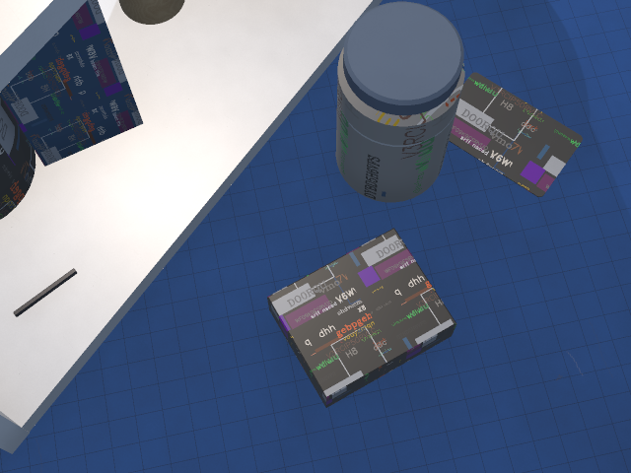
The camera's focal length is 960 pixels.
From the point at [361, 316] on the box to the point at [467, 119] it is 0.164 meters.
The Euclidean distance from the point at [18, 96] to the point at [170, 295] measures 0.15 meters.
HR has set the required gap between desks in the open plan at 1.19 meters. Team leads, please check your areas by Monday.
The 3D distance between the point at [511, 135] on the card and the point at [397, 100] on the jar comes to 0.16 meters.
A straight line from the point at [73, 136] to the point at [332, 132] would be 0.166 meters long.
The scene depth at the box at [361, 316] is 0.559 meters.
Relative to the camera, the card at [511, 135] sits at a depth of 0.632 meters.
